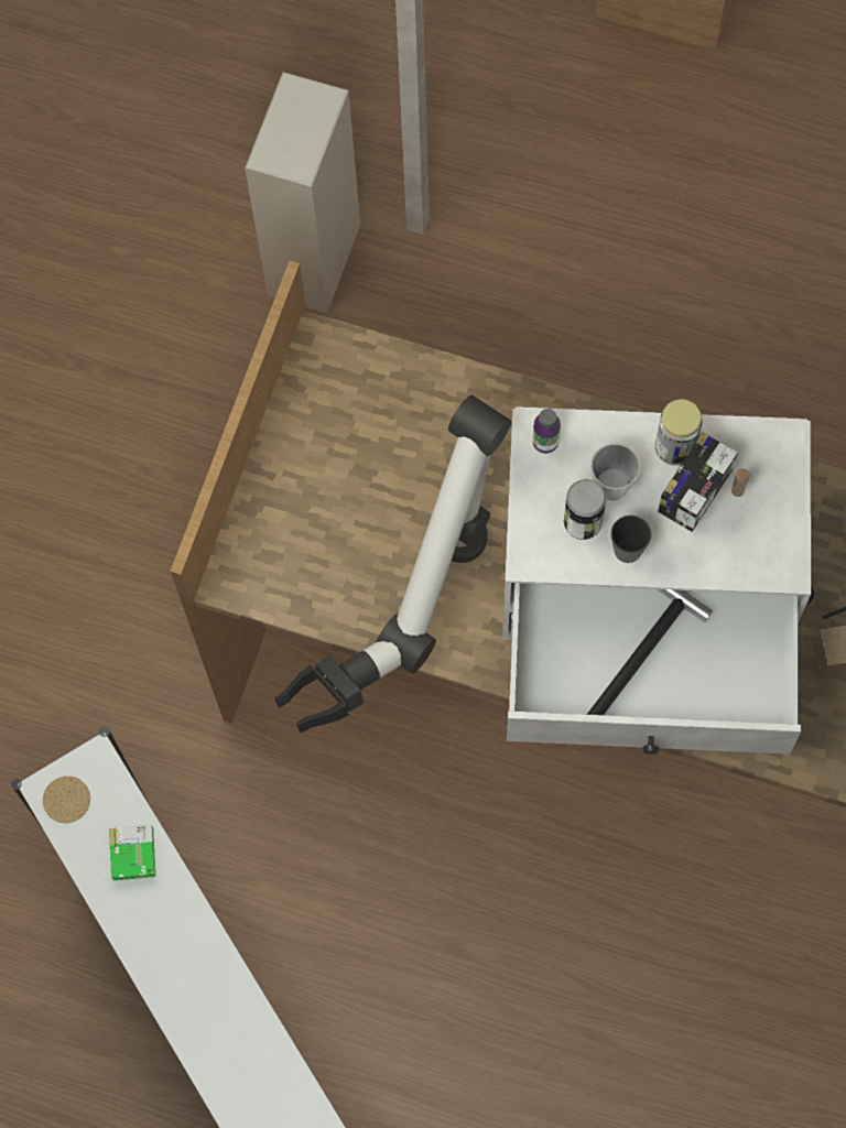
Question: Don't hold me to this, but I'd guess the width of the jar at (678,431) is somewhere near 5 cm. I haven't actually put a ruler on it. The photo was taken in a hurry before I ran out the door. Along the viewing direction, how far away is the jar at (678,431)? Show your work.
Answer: True size ≈ 7.0 cm
Opposite edges: (658, 428), (699, 436)
Size in the image = sqrt((699 - 658)^2 + (436 - 428)^2) = 42 px
Focal length ≈ 2380 px
Distance from the camera = focal length * true size / size in the image = 2380 * 7.0 / 42 = 396.7 cm
